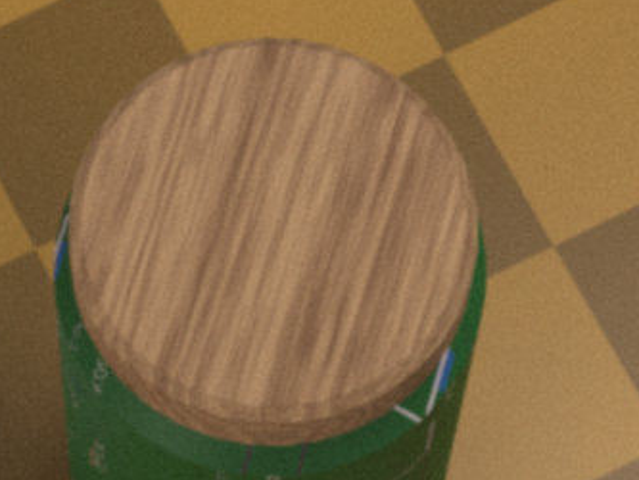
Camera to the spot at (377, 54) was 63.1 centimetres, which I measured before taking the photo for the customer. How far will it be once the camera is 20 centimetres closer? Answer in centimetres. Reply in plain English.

That comes to 43.1 centimetres.

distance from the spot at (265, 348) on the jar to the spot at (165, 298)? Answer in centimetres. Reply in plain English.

Straight line: 1.3 centimetres.

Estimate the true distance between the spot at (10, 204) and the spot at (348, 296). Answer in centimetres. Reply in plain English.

Straight line: 14.3 centimetres.

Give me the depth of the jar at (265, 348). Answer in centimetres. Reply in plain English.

Depth: 48.5 centimetres.

